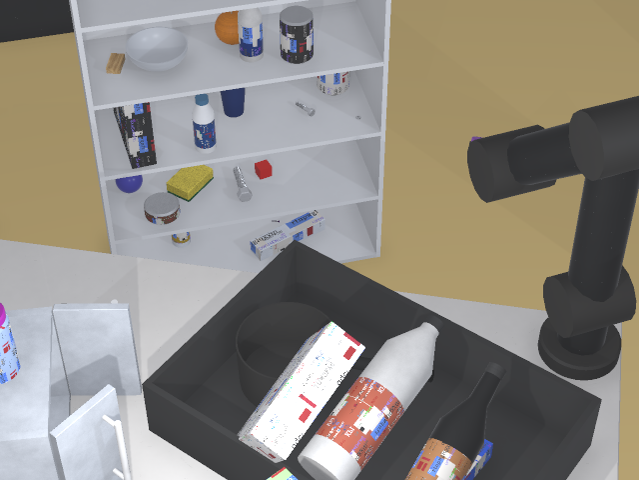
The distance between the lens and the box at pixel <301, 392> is 1.91 m.
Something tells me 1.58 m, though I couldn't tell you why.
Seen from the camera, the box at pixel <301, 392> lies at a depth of 1.91 m.
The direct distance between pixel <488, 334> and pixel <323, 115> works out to 0.98 m.
